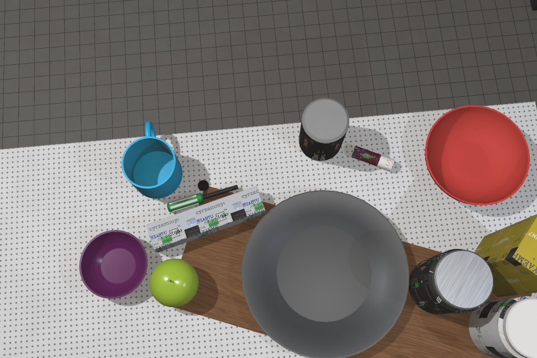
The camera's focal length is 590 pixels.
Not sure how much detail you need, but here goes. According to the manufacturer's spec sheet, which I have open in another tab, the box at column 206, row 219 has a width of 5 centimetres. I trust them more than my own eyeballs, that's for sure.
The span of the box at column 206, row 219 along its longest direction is 20 centimetres.
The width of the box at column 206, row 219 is 5 centimetres.
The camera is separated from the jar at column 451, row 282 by 84 centimetres.
